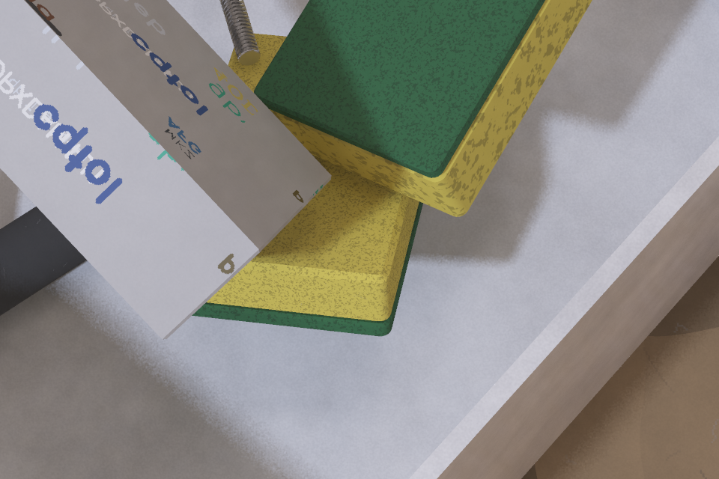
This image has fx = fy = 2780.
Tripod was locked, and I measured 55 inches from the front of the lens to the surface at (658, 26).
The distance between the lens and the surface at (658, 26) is 55 inches.
